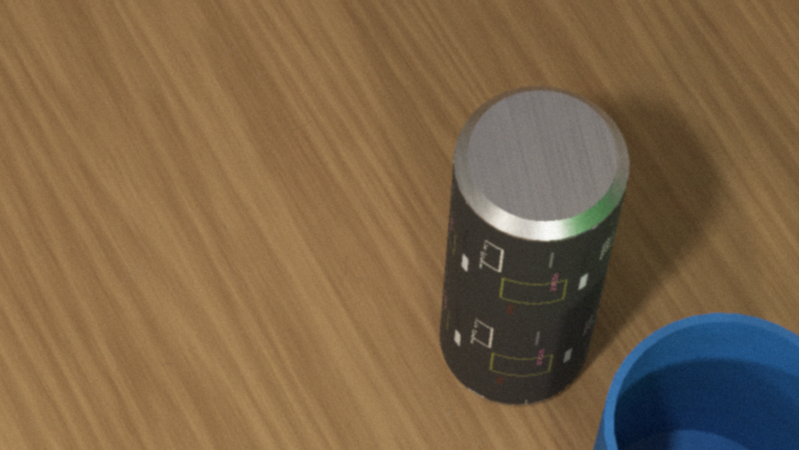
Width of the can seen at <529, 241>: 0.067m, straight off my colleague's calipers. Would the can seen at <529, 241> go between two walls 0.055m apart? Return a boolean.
false
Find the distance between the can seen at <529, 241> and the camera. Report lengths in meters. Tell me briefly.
The can seen at <529, 241> has a depth from the camera of 0.868m.
